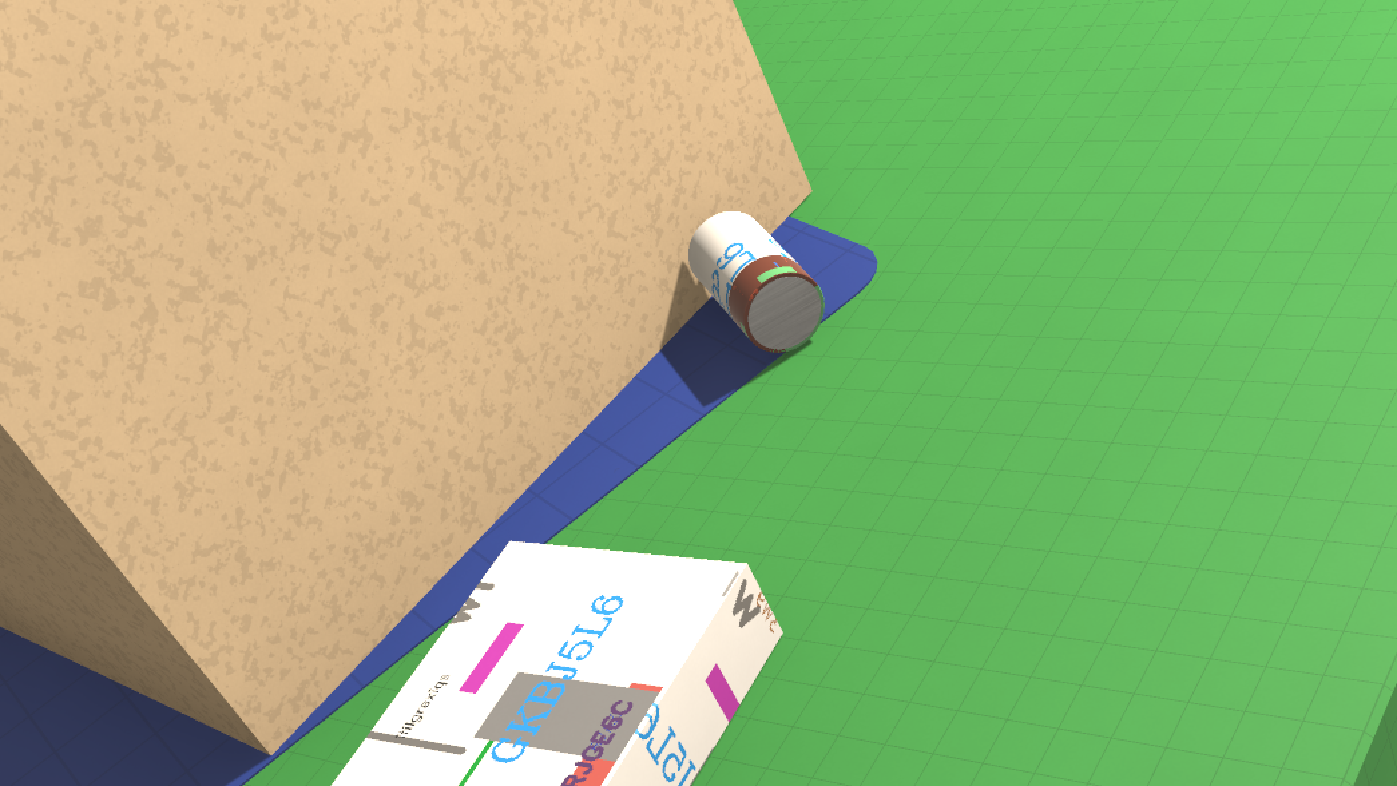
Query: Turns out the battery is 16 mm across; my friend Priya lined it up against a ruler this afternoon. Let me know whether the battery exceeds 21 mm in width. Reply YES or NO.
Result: NO
